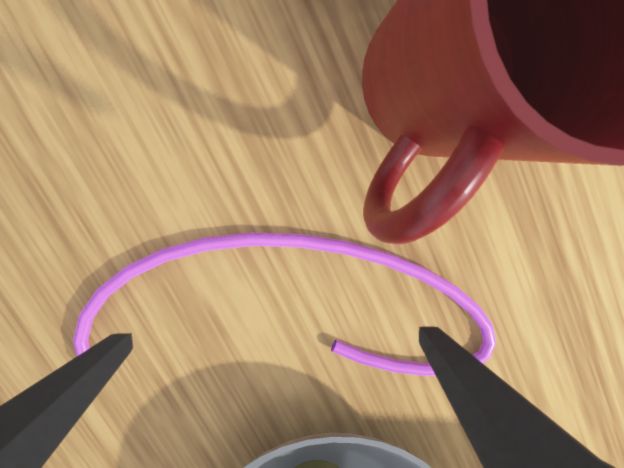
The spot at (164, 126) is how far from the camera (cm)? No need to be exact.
about 18 cm
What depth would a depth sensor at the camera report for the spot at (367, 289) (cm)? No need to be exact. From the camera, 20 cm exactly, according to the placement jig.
20 cm
